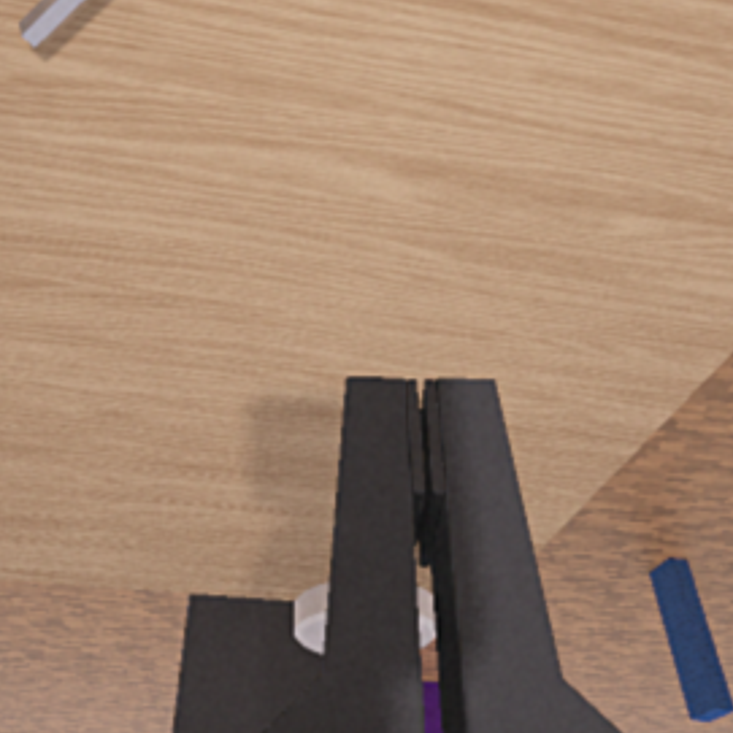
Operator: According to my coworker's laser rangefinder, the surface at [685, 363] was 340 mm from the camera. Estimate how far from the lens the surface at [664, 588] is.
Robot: 2563 mm.
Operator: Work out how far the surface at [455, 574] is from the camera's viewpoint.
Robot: 93 mm.
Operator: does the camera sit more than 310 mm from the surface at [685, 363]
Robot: yes
